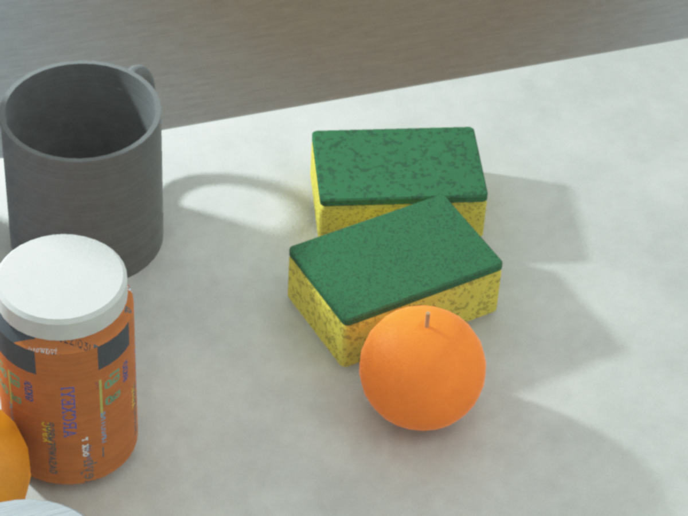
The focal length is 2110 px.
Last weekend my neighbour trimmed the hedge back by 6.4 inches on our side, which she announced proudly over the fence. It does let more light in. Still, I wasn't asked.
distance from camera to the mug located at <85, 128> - 50 inches
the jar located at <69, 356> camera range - 41.5 inches
